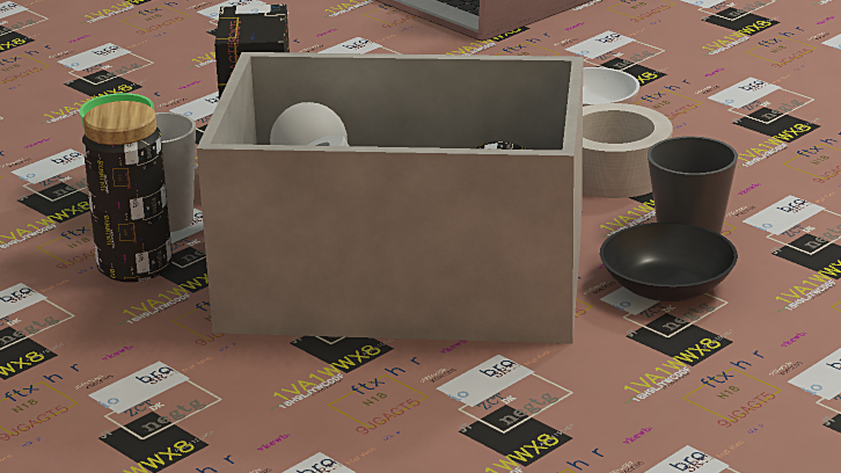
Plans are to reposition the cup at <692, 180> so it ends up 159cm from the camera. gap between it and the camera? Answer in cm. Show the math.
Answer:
Real size ~ 7.1 cm
Opposite edges: (650, 174), (730, 188)
Apparent size = sqrt((730 - 650)**2 + (188 - 174)**2) = 81 px
Focal length ~ 2070 px
Distance from the camera = focal length * real size / apparent size = 2070 * 7.1 / 81 = 181.4 cm
